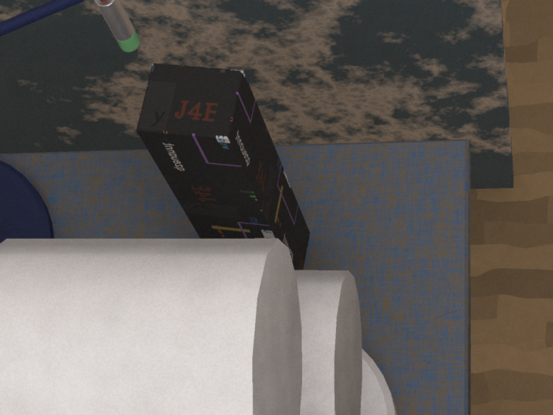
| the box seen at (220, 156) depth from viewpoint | 0.7 meters |
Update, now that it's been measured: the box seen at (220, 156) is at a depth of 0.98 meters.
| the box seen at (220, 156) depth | 0.98 meters |
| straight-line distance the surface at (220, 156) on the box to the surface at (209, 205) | 0.09 meters |
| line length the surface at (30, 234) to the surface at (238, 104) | 0.36 meters |
